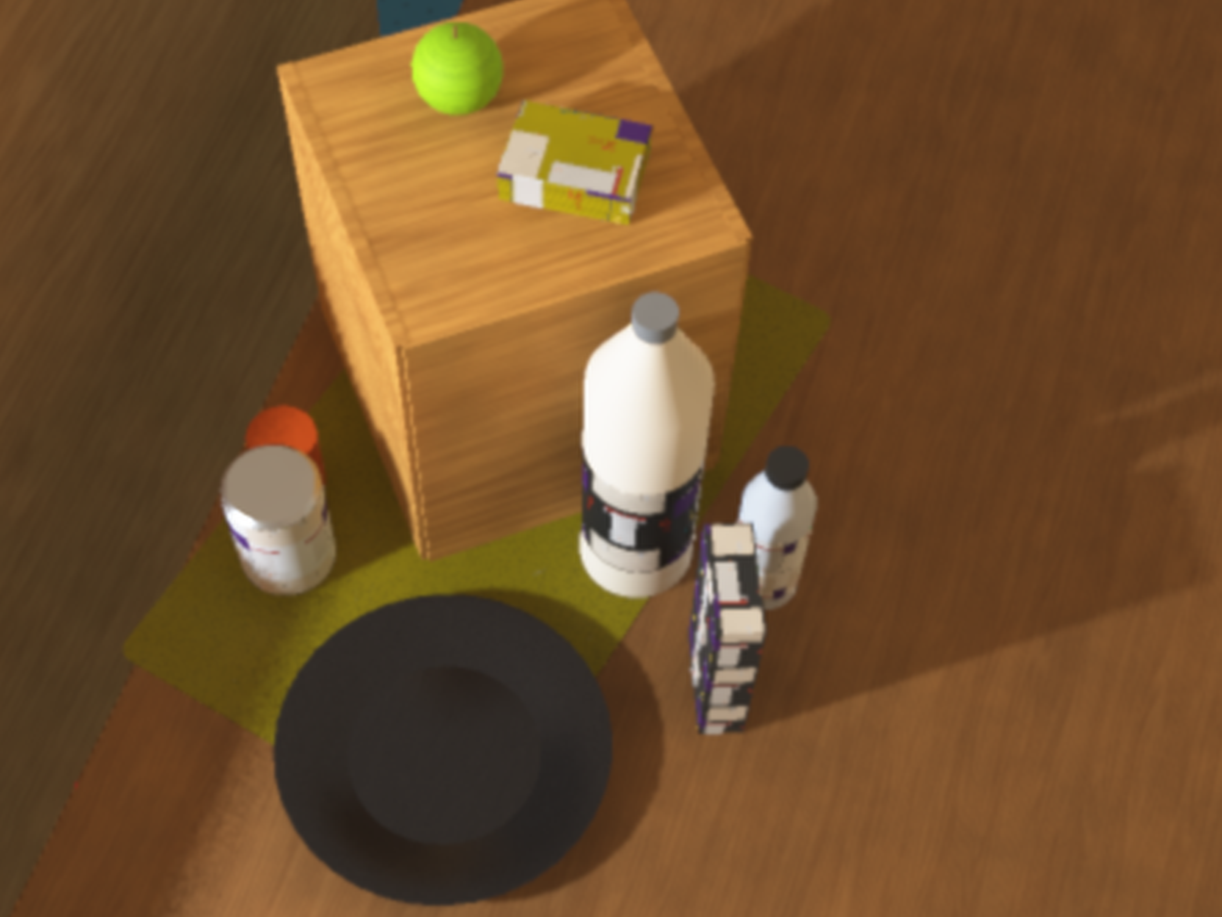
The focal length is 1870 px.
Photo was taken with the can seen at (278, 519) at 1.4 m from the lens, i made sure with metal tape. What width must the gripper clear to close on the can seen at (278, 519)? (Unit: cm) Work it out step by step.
Distance ≈ 140.0 cm (given)
Opposite edges: (234, 529), (326, 510)
Size in pixels = √((326 - 234)² + (529 - 510)²) = 94 px
Physical size = distance · size in pixels / focal length = 140.0 · 94 / 1870 = 7.0 cm
